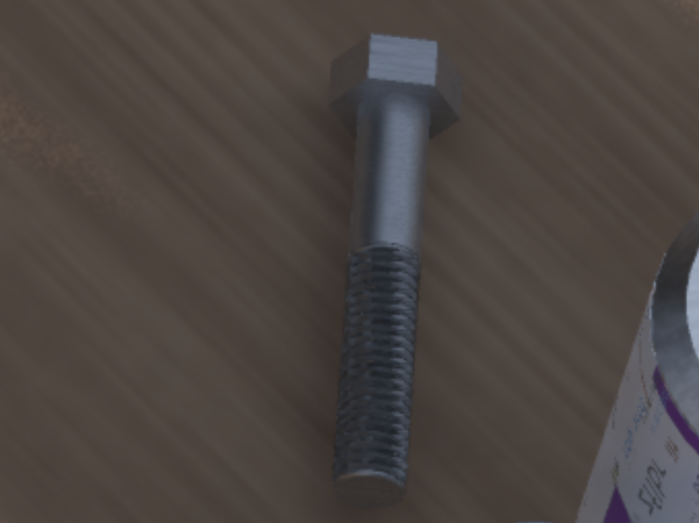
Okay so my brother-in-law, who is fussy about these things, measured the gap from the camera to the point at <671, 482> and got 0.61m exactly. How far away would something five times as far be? 3.05m
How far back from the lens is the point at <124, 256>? Approximately 0.726m
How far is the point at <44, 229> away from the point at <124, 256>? Approximately 0.011m
